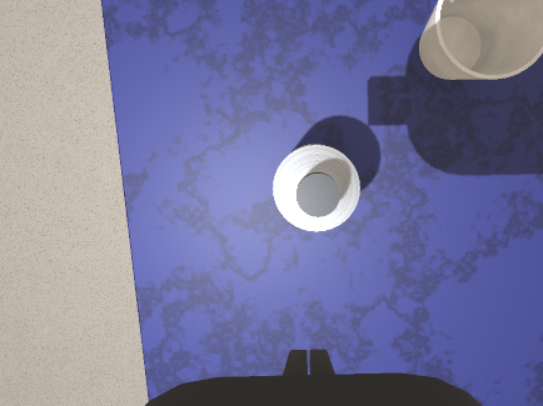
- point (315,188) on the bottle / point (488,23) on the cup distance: 9.7 inches
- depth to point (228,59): 18.4 inches
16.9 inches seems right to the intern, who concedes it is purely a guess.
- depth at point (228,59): 18.4 inches
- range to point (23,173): 45.4 inches
